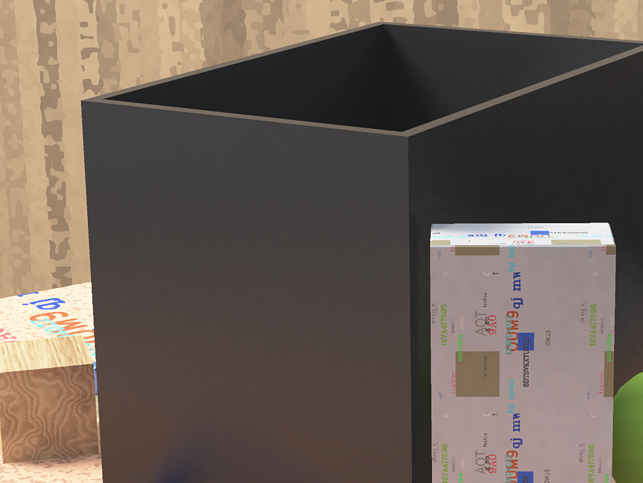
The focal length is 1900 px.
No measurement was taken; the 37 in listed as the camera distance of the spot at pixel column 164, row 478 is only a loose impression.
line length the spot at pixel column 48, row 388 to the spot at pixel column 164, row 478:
4.2 in
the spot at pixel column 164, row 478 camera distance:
40.4 in
